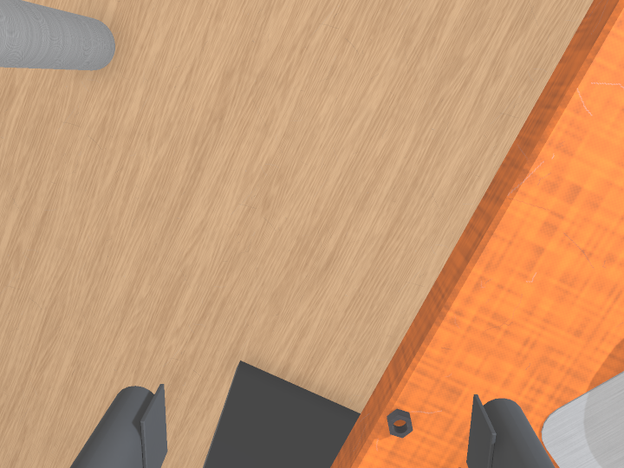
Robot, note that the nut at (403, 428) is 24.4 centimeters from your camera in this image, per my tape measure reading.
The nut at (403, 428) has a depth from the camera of 24.4 centimeters.
